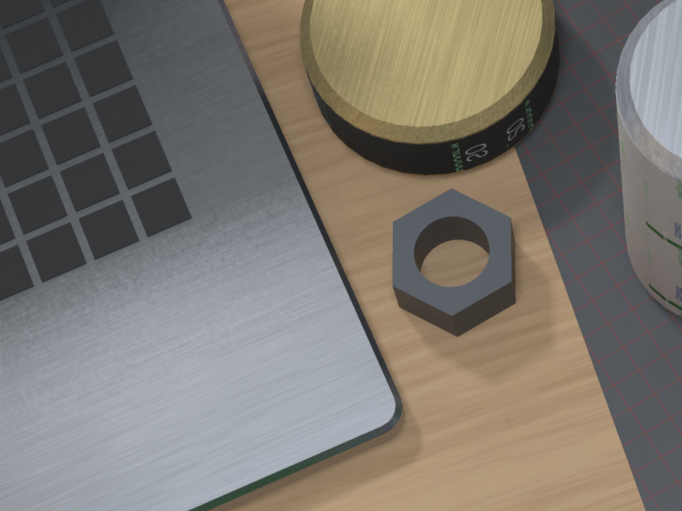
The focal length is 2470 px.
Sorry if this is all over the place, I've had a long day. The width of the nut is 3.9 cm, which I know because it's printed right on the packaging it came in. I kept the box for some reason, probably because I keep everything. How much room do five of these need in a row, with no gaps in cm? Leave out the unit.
19.5
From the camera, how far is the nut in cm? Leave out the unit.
80
